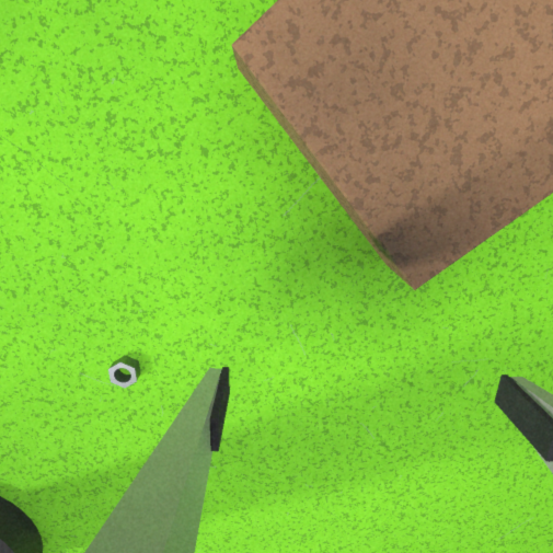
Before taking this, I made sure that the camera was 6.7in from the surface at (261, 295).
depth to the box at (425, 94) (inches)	4.4
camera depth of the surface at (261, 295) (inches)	6.7
